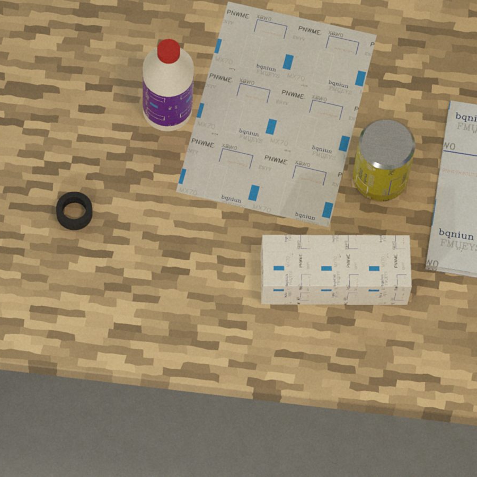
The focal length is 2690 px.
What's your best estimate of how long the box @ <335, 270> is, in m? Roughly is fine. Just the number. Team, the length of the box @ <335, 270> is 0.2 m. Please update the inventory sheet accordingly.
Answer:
0.2
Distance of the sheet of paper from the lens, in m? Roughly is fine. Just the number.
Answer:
3.8
